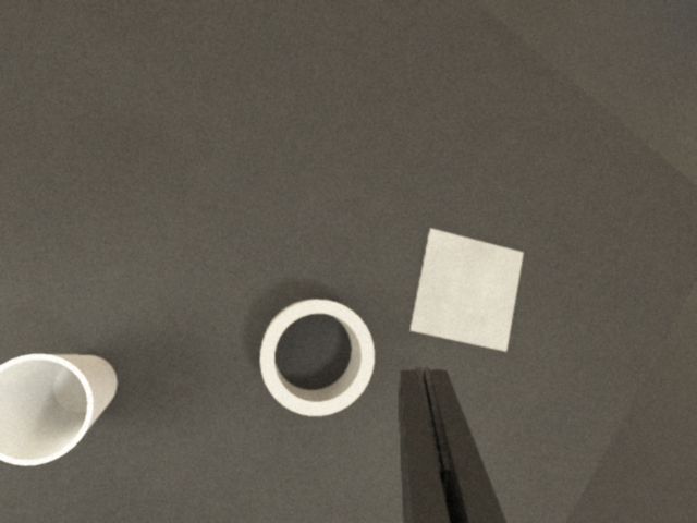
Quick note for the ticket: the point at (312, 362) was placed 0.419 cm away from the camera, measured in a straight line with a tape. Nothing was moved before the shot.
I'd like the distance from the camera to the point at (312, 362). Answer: About 0.419 m, going by the photo. Is 0.419 cm a typo?
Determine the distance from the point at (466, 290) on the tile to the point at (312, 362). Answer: 0.176 m.
